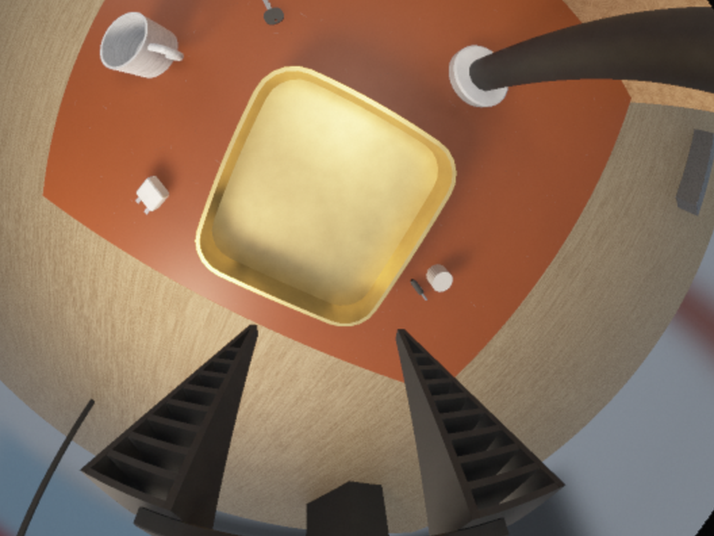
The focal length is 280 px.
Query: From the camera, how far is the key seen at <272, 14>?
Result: 0.251 m
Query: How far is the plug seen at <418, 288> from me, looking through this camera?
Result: 0.437 m
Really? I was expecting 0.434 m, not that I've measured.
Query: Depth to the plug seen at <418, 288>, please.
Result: 0.437 m
